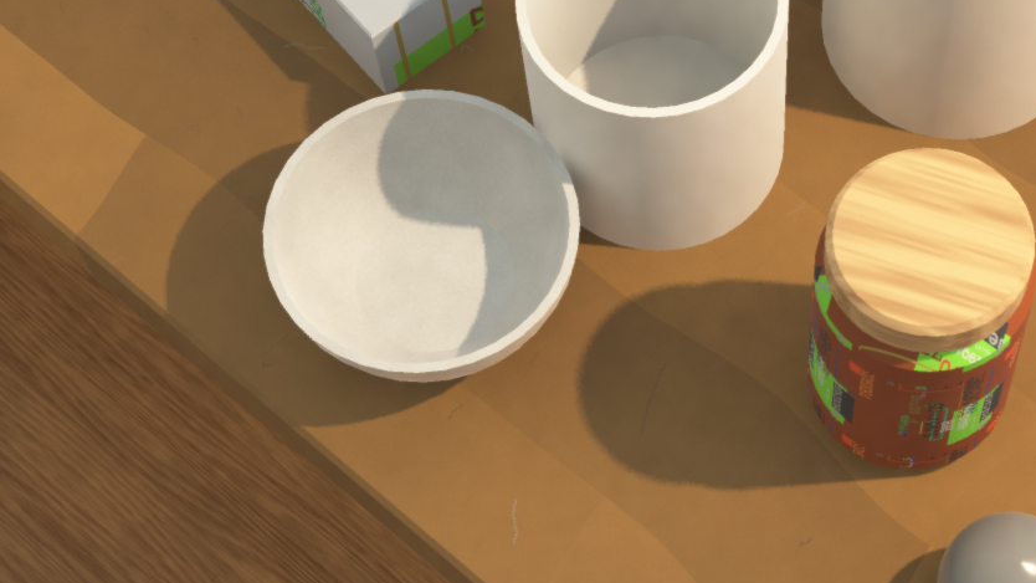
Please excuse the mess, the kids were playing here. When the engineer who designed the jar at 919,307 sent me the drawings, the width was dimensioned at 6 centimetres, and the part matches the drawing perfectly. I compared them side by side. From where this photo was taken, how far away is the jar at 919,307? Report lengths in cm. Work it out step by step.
True size ≈ 6.0 cm (from the question)
Endpoints: (813, 300), (1027, 317)
Size in pixels = √((1027 − 813)² + (317 − 300)²) = 215 px
Focal length ≈ 2410 px
Distance = focal length × true size ÷ size in pixels = 2410 × 6.0 ÷ 215 = 67.3 cm
